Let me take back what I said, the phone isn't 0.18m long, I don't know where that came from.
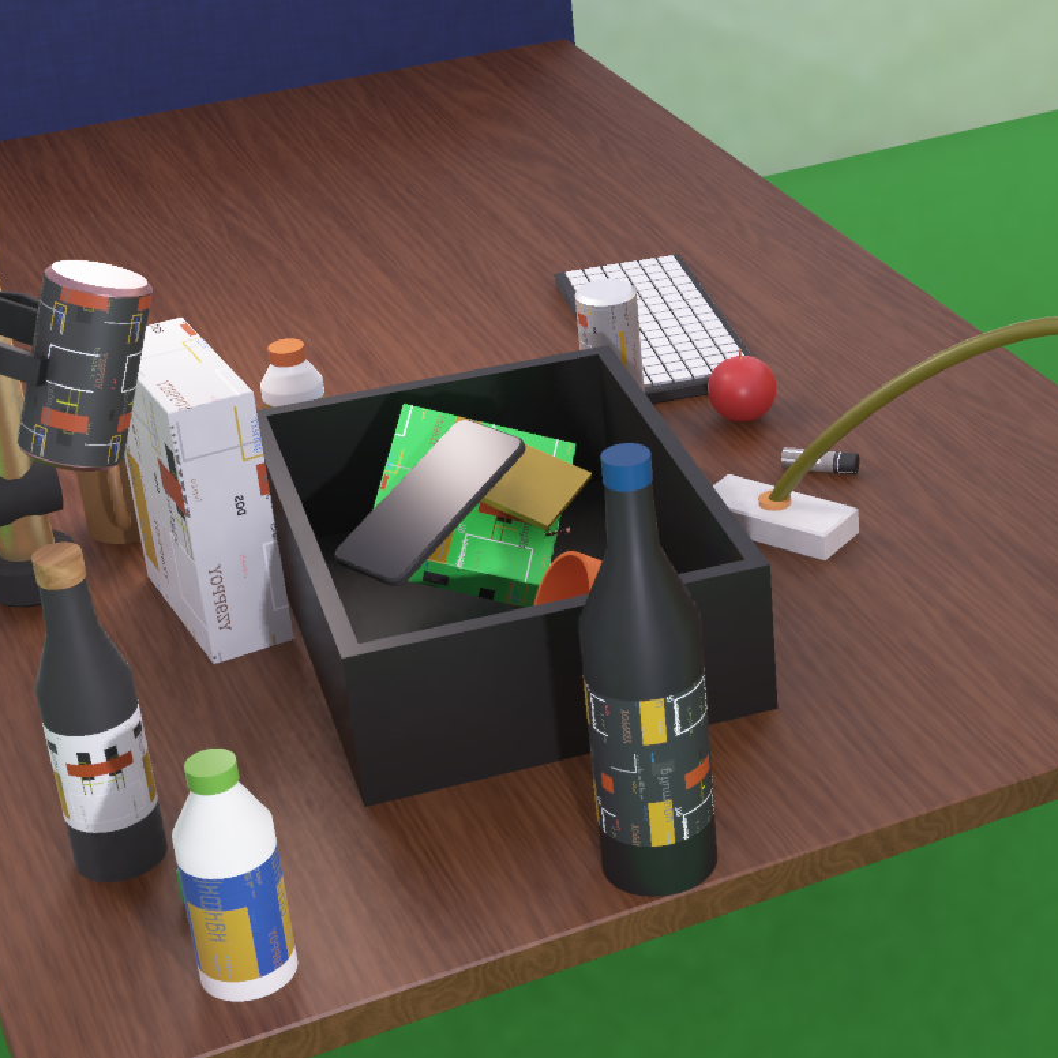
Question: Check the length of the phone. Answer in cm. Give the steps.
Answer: Distance ≈ 179.3 cm
Opposite edges: (363, 573), (498, 430)
Size in the image = √((498 − 363)² + (573 − 430)²) = 197 px
Focal length ≈ 2420 px
Actual size = distance × size in the image ÷ focal length = 179.3 × 197 ÷ 2420 = 14.6 cm
